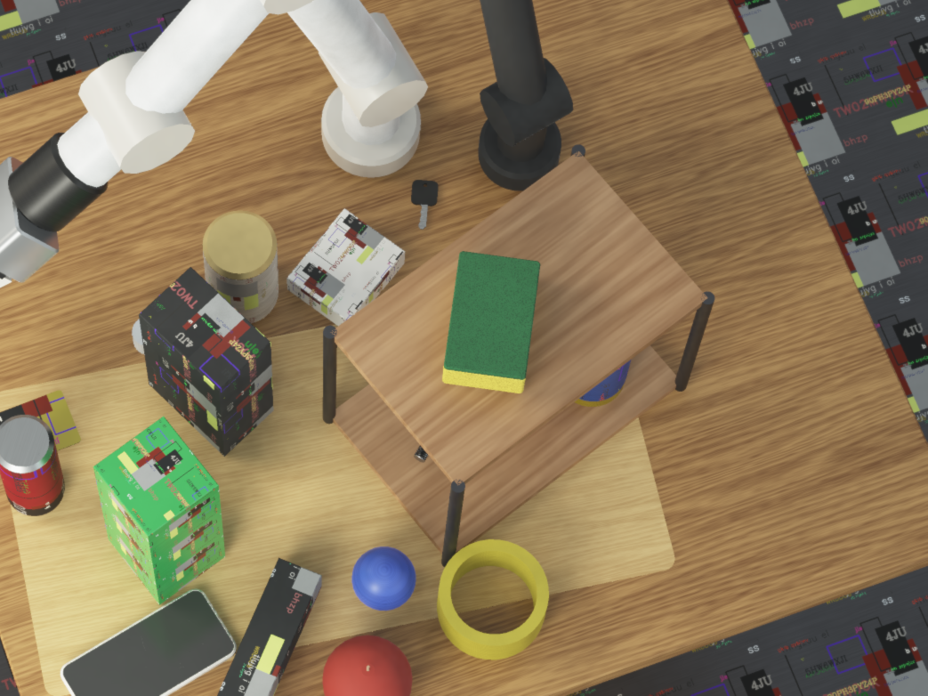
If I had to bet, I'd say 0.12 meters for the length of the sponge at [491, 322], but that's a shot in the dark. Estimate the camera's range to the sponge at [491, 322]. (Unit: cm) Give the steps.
Physical span ~ 11.1 cm
Edge pixels: (482, 387), (500, 256)
Span in pixels = sqrt((500 - 482)**2 + (387 - 256)**2) = 132 px
Focal length ~ 3220 px
Depth = focal length * physical span / span in pixels = 3220 * 11.1 / 132 = 270.8 cm
